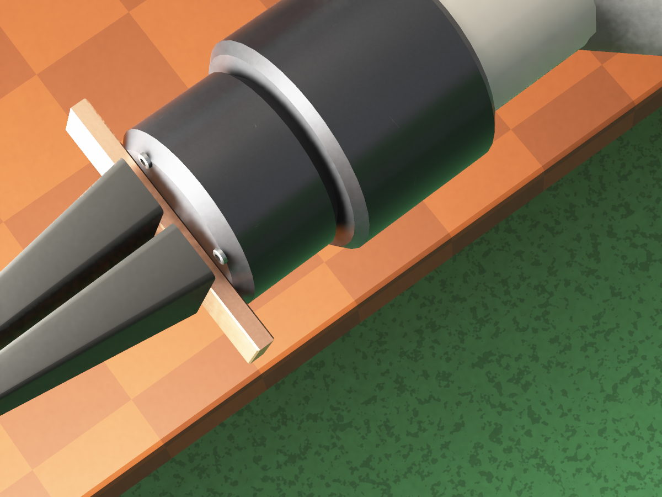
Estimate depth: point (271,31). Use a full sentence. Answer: The scene depth at point (271,31) is 57.2cm.
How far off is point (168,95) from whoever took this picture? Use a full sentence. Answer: Point (168,95) has a depth from the camera of 96.8cm.
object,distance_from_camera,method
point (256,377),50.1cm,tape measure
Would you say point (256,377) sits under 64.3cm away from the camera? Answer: Yep
